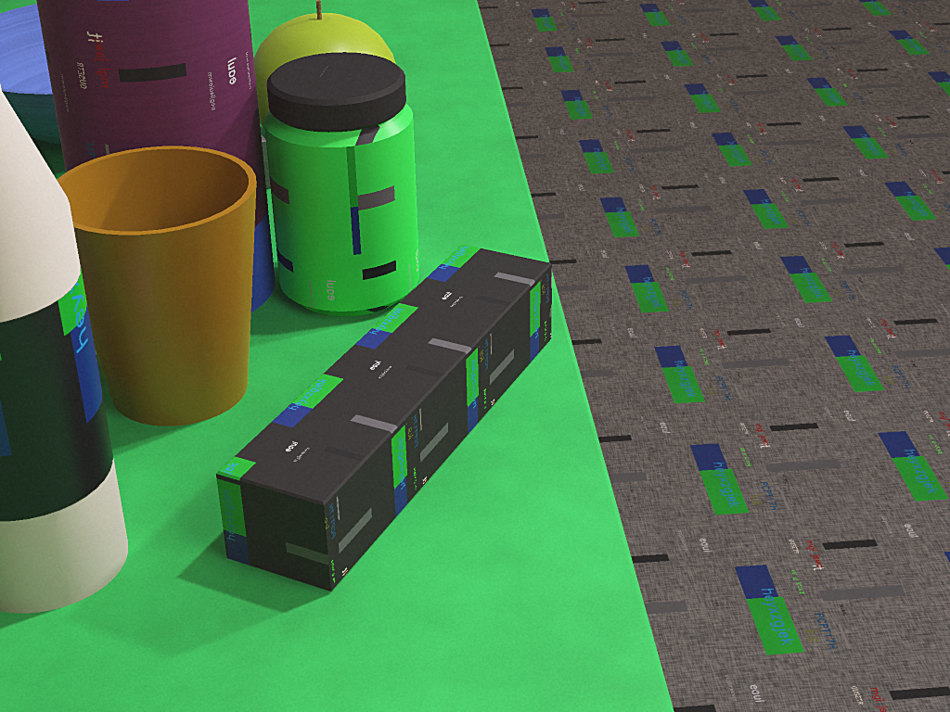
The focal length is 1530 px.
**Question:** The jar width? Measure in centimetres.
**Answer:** 6.4 cm

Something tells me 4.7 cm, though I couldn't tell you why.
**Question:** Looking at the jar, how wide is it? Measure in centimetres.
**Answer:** 6.4 cm

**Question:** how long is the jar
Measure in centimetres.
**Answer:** 11.8 cm

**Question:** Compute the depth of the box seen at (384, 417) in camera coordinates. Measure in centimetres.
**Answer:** 56 cm

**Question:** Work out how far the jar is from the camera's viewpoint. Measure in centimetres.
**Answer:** 66.1 cm

